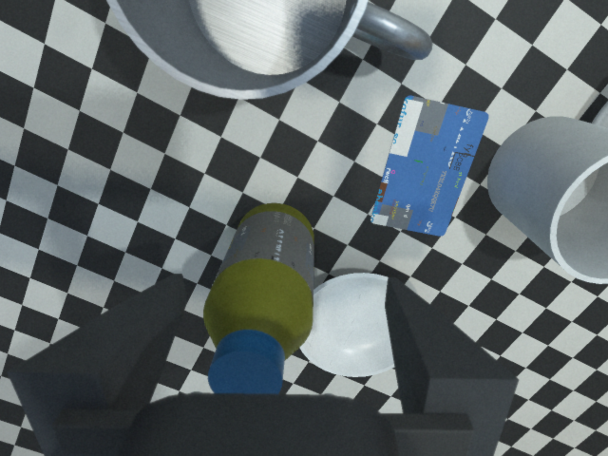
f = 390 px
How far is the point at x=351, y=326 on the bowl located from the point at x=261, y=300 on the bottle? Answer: 0.145 meters
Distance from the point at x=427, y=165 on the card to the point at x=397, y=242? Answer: 0.058 meters
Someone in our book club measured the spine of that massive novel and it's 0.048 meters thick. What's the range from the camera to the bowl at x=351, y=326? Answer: 0.302 meters
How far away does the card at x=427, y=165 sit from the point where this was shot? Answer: 0.251 meters
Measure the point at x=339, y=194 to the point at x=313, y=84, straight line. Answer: 0.071 meters
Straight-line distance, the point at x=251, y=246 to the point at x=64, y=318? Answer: 0.196 meters
